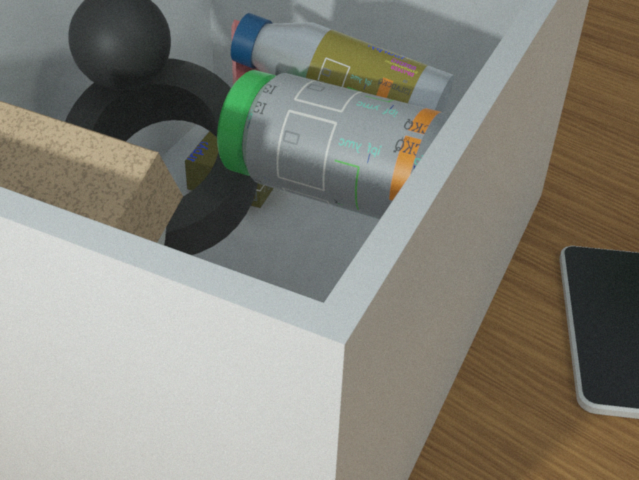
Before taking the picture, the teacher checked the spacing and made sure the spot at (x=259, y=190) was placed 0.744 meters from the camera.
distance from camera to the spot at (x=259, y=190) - 0.744 meters
